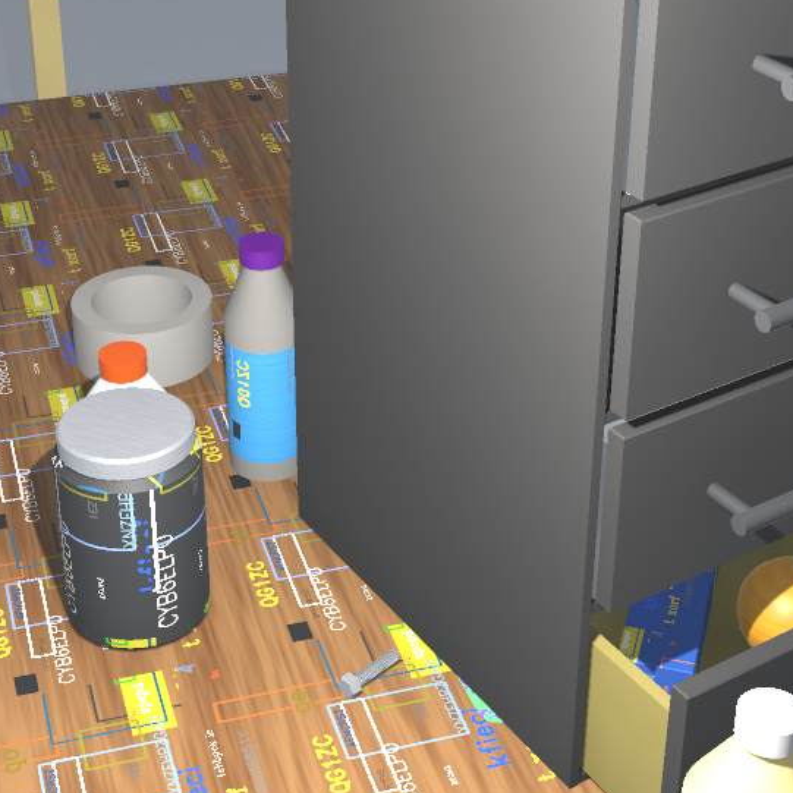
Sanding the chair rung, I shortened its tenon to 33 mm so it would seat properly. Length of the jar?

154 mm or so.

